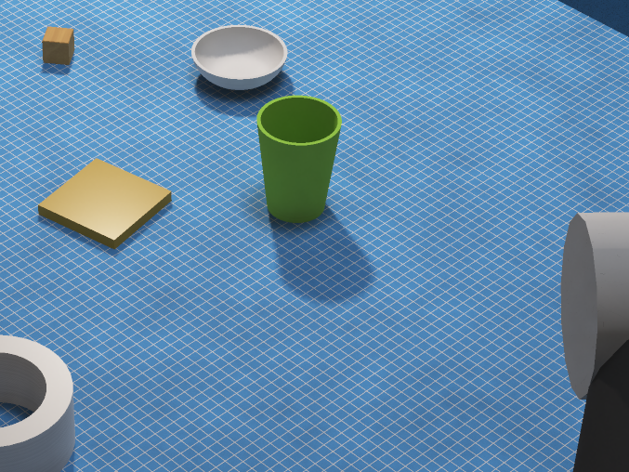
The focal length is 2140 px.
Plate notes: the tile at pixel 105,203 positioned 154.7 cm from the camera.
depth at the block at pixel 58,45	168.6 cm.
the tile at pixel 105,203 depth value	154.7 cm.
